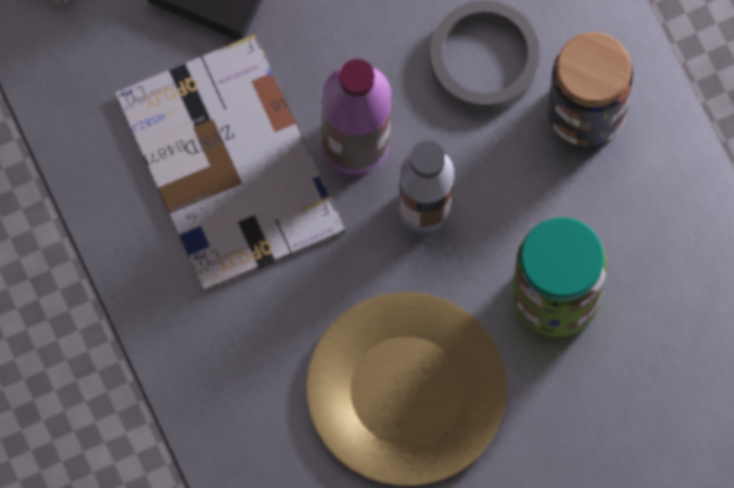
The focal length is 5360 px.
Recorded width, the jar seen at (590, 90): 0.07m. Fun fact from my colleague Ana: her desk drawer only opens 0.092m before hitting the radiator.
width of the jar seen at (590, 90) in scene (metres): 0.07
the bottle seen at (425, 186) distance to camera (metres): 4.82
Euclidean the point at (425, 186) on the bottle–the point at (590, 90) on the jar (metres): 0.17
